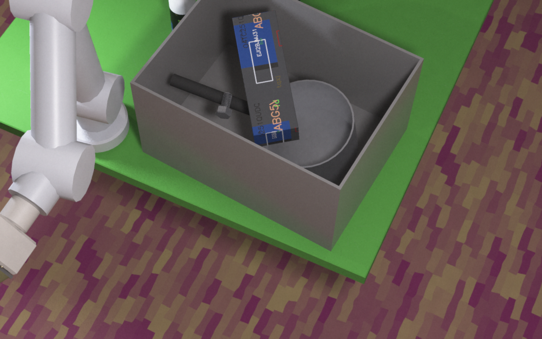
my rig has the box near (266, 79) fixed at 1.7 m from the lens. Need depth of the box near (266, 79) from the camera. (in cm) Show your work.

Depth = 170.0 cm (given)
There's nothing to calculate: the depth is 170.0 cm.
